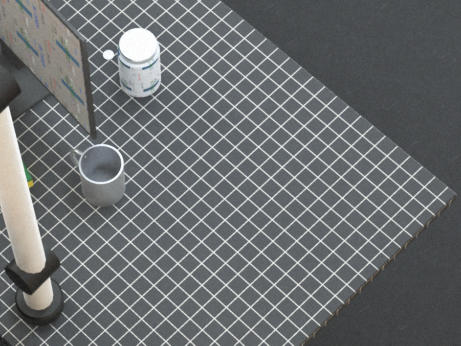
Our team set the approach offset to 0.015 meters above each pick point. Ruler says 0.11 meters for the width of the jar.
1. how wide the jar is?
0.11 meters
